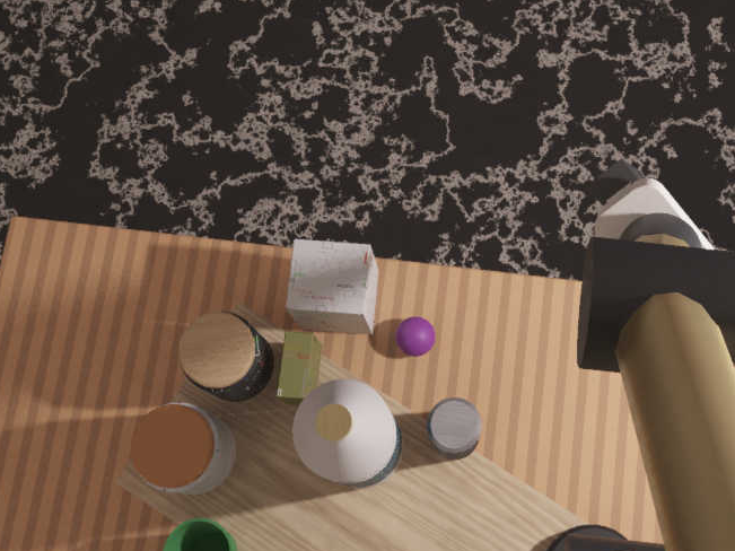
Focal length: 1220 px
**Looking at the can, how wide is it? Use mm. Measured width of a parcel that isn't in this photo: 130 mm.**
51 mm

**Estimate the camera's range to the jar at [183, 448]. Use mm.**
1181 mm

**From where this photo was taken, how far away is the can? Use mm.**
1174 mm

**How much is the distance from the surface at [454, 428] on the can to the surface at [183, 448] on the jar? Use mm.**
263 mm

